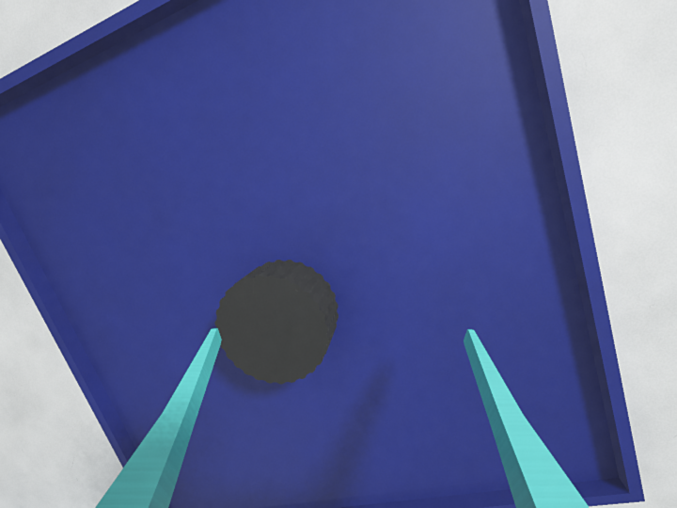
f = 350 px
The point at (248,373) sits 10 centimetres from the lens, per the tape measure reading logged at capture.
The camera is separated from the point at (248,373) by 10 centimetres.
